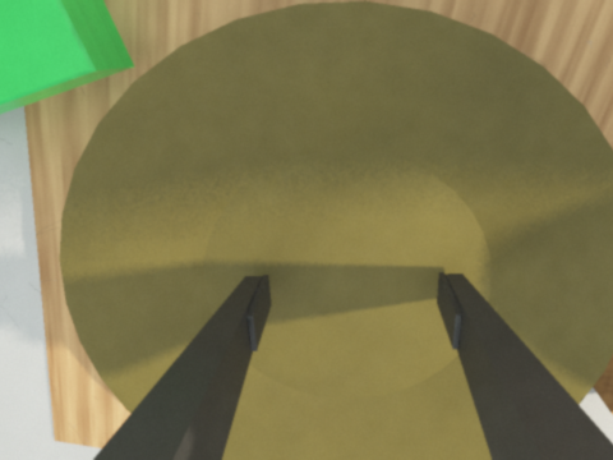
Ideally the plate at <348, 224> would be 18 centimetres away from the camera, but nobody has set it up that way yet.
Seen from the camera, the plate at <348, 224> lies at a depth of 13.8 centimetres.
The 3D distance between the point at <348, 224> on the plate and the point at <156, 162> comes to 6 centimetres.
